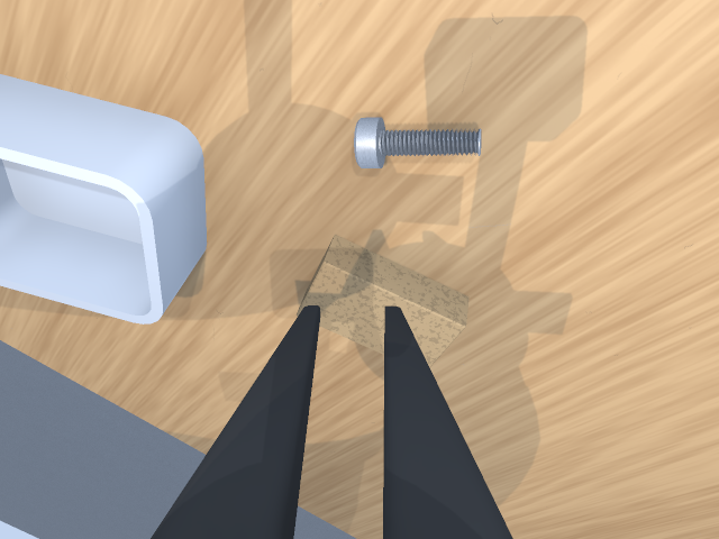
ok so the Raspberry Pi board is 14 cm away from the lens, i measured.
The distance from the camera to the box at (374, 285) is 29.6 cm.
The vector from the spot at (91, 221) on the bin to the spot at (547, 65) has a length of 27 cm.
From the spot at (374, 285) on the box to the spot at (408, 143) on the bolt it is 8.2 cm.
